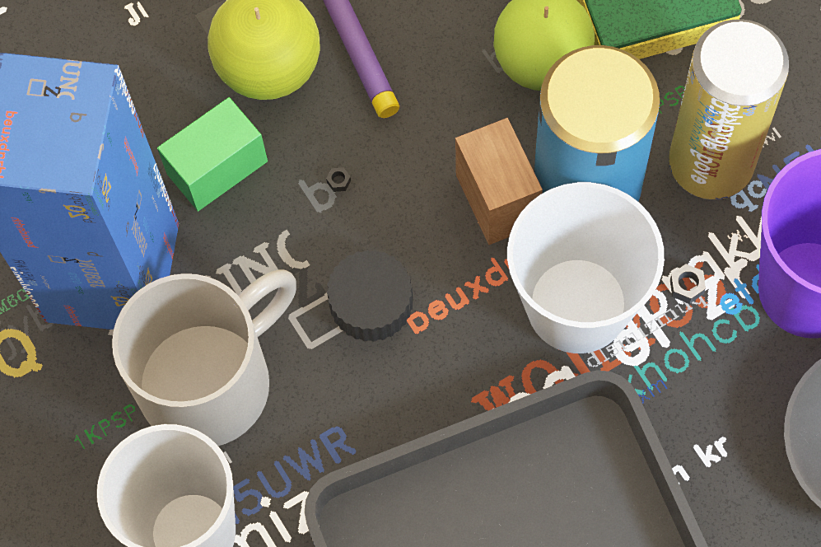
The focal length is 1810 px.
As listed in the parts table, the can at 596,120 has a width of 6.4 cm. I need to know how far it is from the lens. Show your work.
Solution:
Actual size ≈ 6.4 cm (as stated)
Edges: (539, 116), (654, 126)
Apparent size = √((654 - 539)² + (126 - 116)²) = 115 px
Distance = focal length × actual size / apparent size = 1810 × 6.4 / 115 = 100.7 cm
